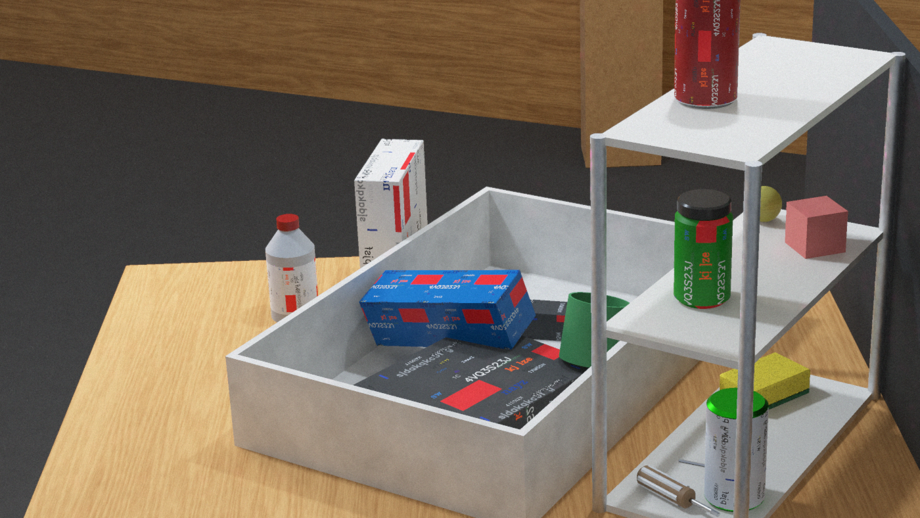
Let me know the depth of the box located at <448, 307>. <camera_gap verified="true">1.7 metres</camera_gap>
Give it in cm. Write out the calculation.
Depth = 170.0 cm (given)
Answer: 170.0 cm
